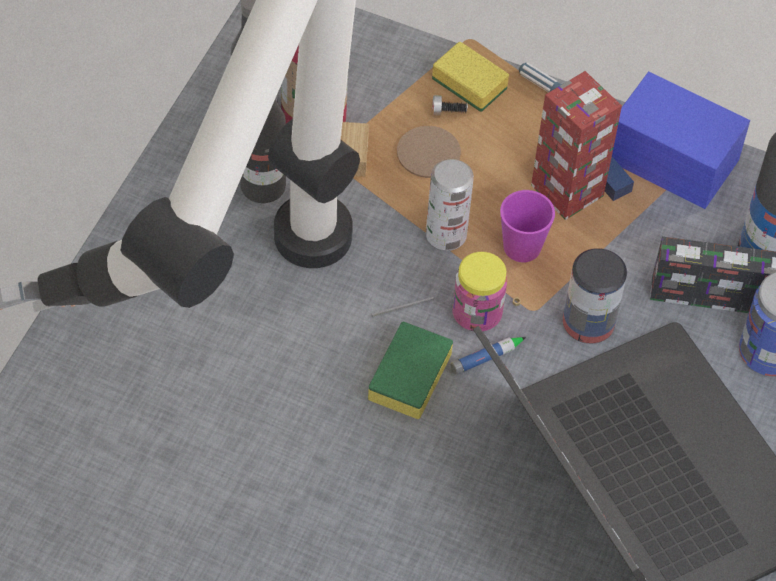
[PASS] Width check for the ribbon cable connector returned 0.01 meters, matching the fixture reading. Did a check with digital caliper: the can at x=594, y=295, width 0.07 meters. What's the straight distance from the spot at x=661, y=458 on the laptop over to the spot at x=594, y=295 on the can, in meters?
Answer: approx. 0.23 meters
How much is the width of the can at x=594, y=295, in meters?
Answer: 0.07 meters
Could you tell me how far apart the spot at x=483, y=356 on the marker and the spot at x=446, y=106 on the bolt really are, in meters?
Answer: approx. 0.42 meters
